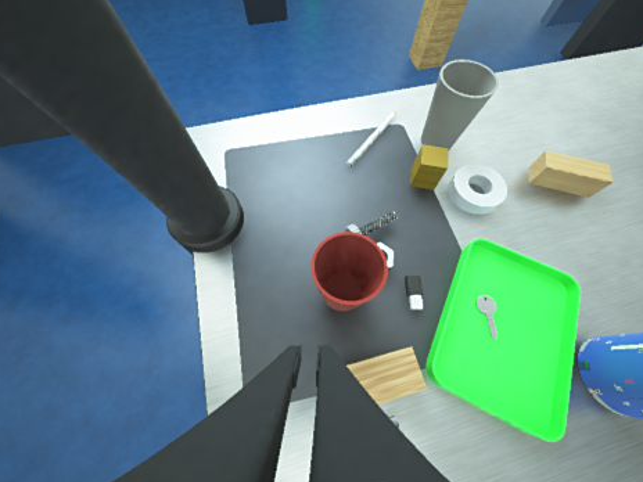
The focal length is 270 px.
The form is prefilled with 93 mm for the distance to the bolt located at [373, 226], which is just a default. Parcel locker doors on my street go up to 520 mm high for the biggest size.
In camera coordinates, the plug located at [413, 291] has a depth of 302 mm.
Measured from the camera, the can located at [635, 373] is 225 mm away.
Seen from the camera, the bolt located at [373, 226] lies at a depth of 329 mm.
